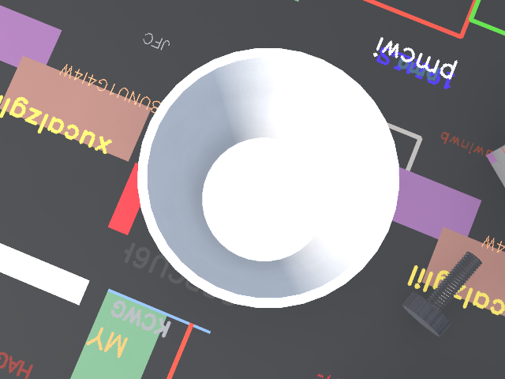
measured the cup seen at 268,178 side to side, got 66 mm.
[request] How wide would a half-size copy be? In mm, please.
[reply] 33 mm.
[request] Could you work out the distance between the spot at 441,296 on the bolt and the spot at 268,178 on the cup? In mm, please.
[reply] Around 68 mm.
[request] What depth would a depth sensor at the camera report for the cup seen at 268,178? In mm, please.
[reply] Around 260 mm.
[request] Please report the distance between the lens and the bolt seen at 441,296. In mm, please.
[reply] Around 250 mm.
